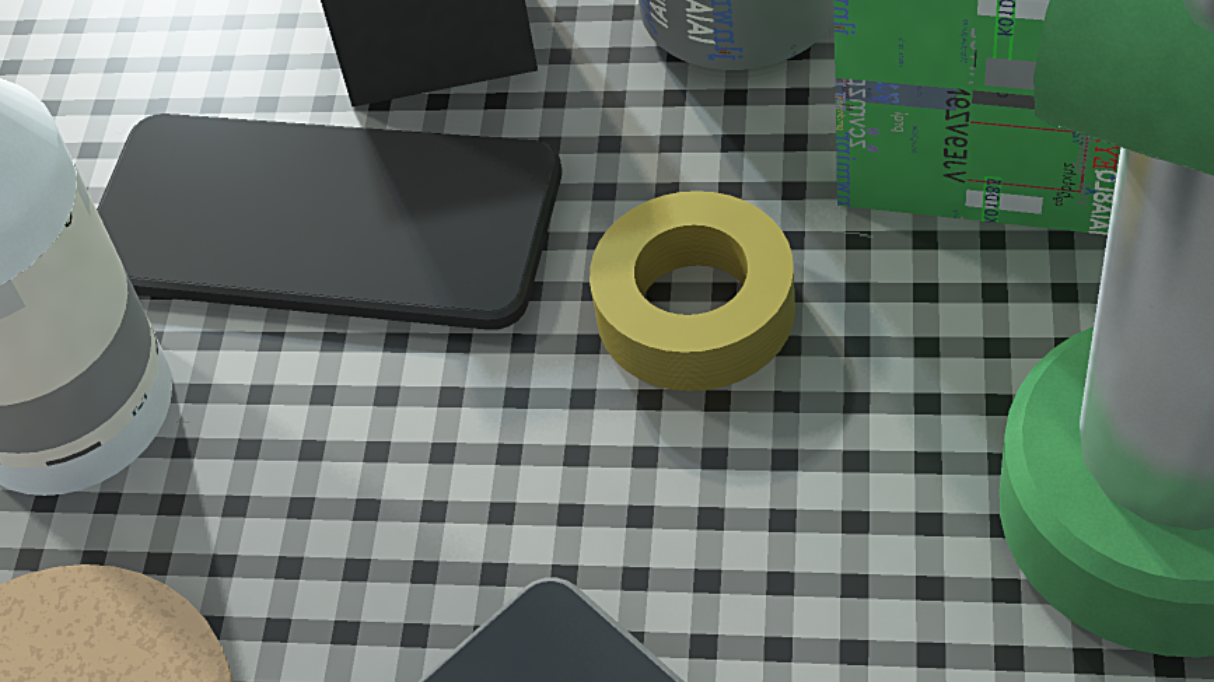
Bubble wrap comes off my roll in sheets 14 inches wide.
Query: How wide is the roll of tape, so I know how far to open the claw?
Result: About 2.2 inches
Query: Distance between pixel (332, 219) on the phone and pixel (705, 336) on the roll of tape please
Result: About 5 inches
